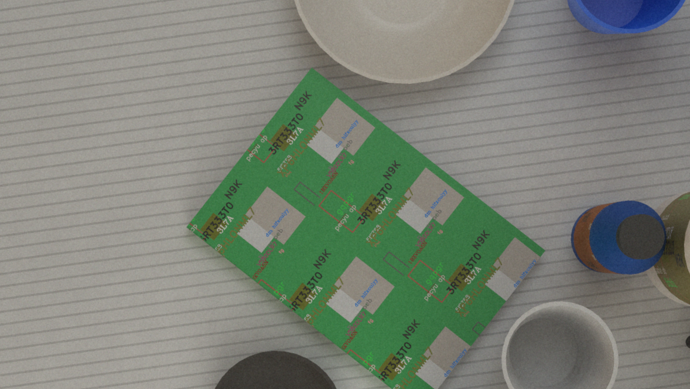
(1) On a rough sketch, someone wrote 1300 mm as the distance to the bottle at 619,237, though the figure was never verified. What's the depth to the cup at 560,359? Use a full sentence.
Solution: The camera sees the cup at 560,359 at a depth of 1251 mm.
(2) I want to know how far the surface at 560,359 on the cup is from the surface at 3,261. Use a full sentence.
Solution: Measured in 3D, the distance from the surface at 560,359 on the cup to the surface at 3,261 is 424 mm.
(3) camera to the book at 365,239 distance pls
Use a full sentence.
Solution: Relative to the camera, the book at 365,239 sits at a depth of 1241 mm.
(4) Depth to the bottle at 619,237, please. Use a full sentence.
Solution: Along the camera's viewing axis, the bottle at 619,237 is 1107 mm out.
